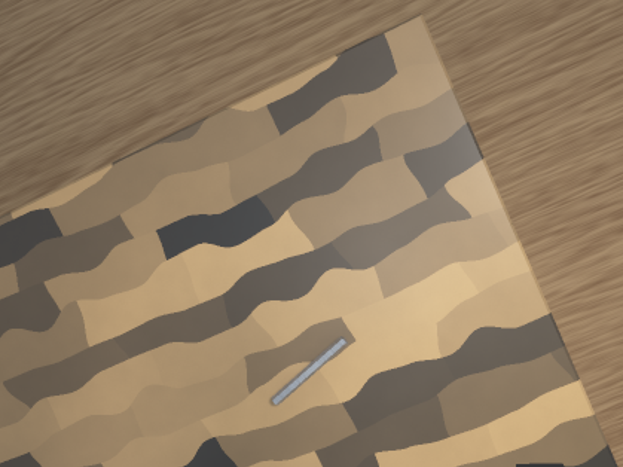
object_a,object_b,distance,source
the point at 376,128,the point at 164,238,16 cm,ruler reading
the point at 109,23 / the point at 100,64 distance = 8 cm
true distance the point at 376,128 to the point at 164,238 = 16 cm
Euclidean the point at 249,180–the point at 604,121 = 89 cm
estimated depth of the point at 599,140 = 109 cm
